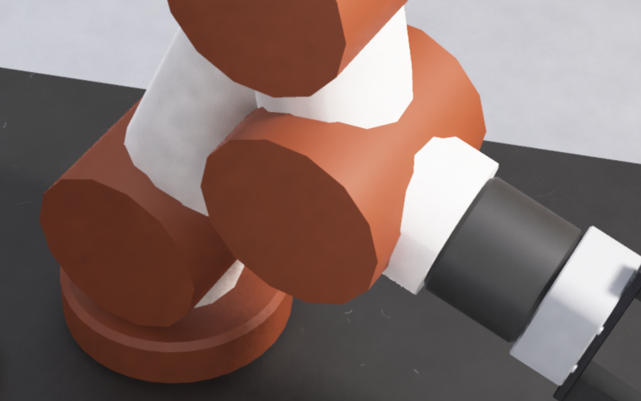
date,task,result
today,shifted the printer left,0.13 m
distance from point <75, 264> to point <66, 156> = 0.18 m.
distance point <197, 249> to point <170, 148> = 0.07 m.
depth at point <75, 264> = 1.29 m.
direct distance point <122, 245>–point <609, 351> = 0.3 m.
